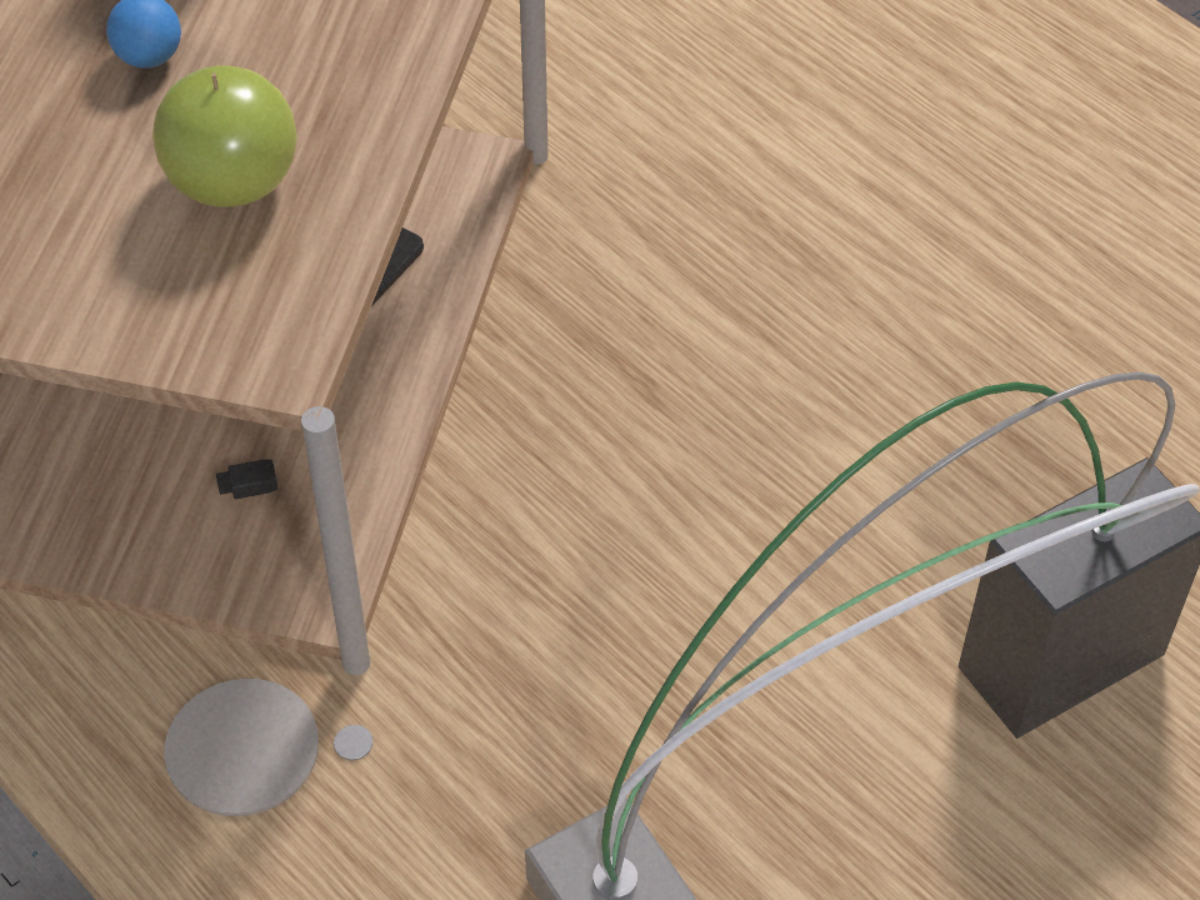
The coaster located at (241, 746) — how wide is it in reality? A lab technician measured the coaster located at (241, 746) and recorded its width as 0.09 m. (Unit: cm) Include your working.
True size = 9.0 cm, as given
There's nothing to calculate: the width is 9.0 cm.
